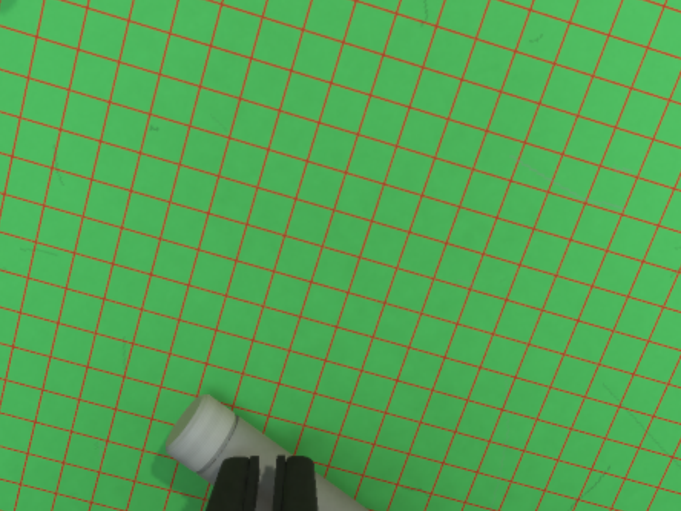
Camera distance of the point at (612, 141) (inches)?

6 inches.

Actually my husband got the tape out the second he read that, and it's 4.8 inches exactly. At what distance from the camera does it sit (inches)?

4.8 inches.

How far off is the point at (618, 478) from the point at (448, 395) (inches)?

1.4 inches.

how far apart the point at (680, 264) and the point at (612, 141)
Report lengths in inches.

1 inch.

